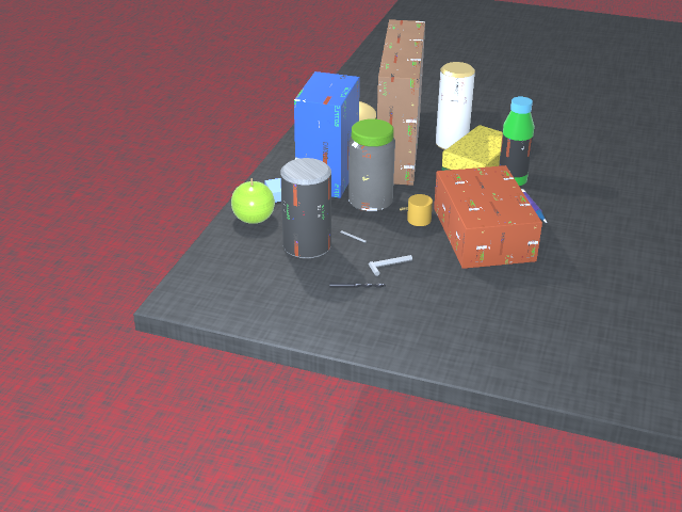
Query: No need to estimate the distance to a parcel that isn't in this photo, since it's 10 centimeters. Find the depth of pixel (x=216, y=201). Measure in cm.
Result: About 271 centimeters.
